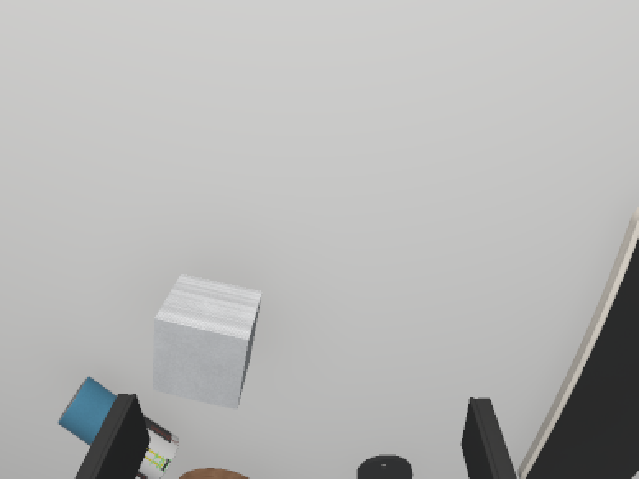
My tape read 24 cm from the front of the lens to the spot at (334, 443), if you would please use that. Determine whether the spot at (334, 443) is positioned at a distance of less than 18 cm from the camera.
nope
